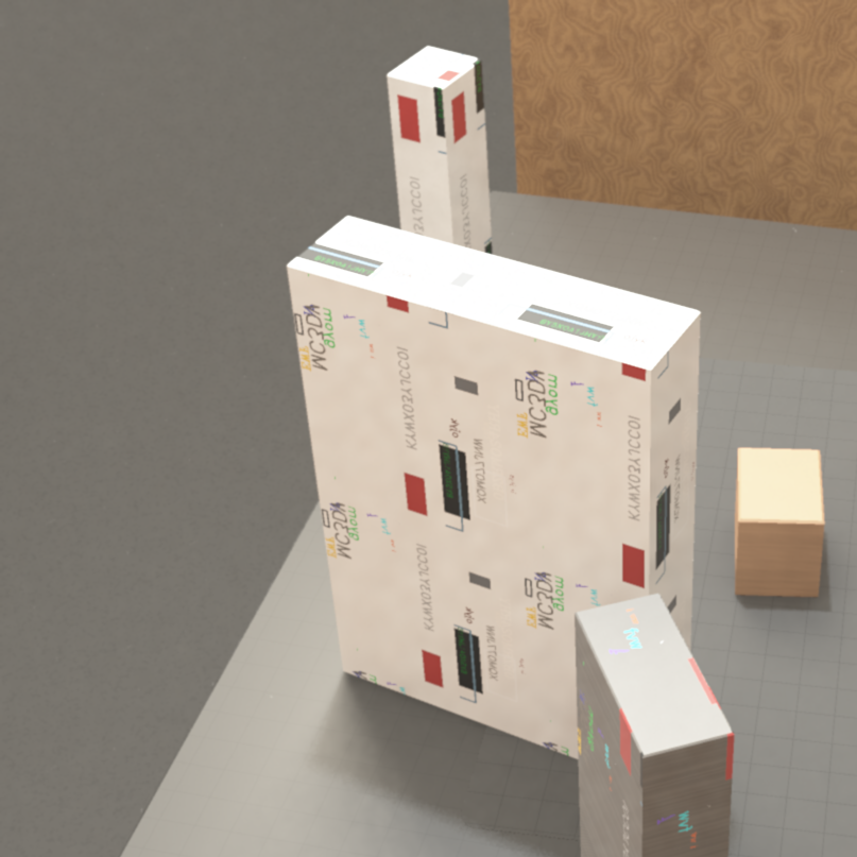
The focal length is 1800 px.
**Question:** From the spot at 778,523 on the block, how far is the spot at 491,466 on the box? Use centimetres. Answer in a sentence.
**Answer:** The spot at 778,523 on the block and the spot at 491,466 on the box are 22.4cm apart.

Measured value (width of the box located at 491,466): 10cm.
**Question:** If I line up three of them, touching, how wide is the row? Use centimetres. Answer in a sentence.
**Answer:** That comes to 30cm.

